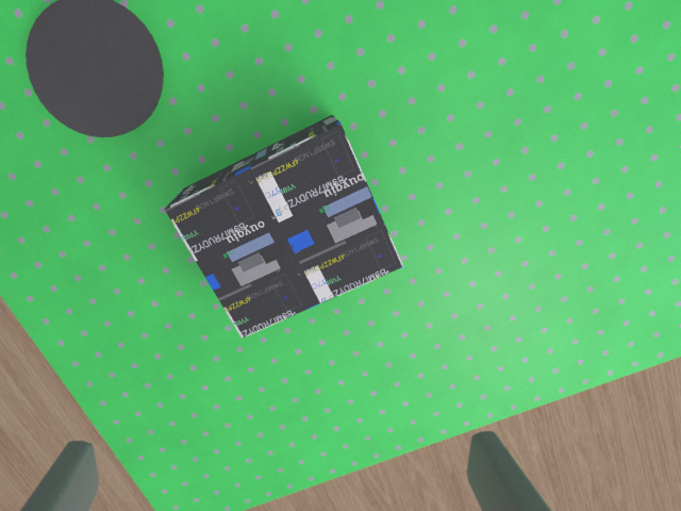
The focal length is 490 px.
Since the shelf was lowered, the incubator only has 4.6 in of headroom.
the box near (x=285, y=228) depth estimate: 12.9 in.
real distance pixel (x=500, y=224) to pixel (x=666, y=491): 64.5 in.
